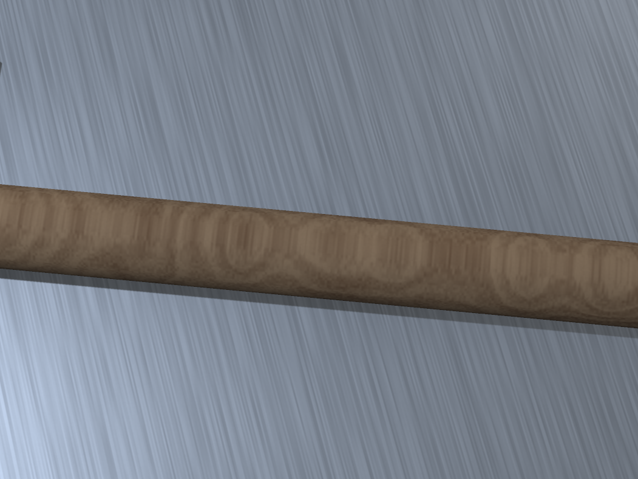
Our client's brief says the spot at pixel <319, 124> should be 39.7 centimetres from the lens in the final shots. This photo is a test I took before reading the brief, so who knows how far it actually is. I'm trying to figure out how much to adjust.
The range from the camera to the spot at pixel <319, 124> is 51.6 centimetres.
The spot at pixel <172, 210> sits 48.3 centimetres from the camera.
